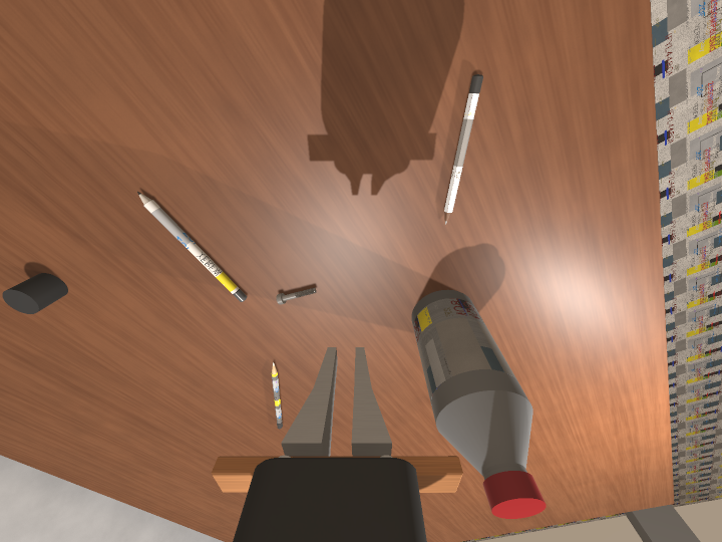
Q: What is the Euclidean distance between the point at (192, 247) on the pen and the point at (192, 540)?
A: 0.82 meters
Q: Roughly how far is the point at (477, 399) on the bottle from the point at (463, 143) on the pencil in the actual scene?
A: 0.19 meters
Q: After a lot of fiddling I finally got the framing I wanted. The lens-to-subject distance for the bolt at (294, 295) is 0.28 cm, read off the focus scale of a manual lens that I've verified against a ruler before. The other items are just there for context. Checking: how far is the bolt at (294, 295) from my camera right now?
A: Roughly 0.28 meters. The 0.28 cm figure must have the wrong number or unit.
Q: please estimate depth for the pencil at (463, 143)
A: 0.2 meters
